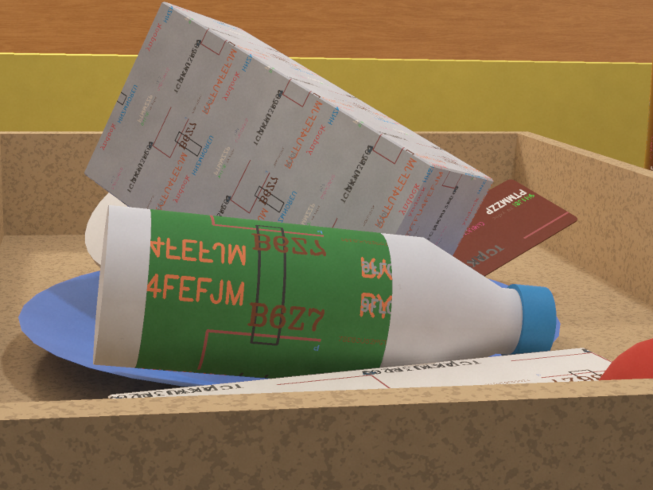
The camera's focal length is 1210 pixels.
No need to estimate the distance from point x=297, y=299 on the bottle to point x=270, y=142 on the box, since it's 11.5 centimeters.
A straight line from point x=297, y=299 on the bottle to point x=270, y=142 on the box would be 11.5 centimeters long.
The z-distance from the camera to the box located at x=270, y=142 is 47.4 centimeters.
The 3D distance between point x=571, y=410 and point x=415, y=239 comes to 14.3 centimeters.
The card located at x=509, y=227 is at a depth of 60.7 centimeters.
